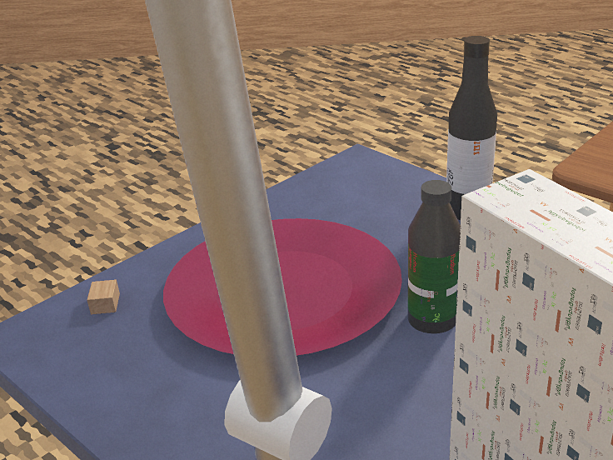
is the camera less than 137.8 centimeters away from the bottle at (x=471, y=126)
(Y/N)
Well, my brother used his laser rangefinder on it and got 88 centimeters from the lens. Y
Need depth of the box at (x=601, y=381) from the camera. 40 centimeters
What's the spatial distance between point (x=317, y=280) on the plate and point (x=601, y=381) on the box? 47.7 centimeters
